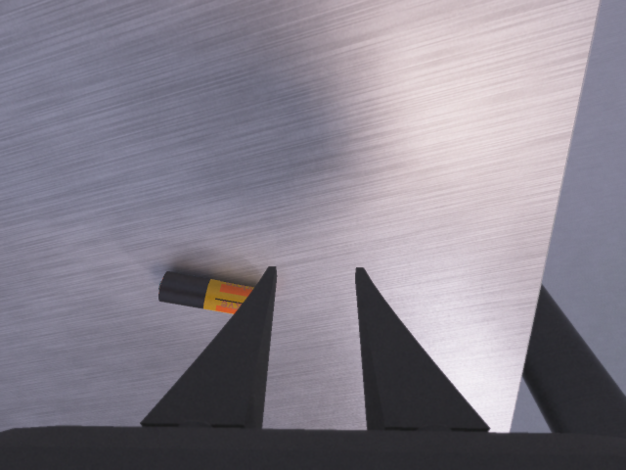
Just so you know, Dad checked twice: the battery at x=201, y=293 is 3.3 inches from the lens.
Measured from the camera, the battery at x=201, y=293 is 3.3 inches away.
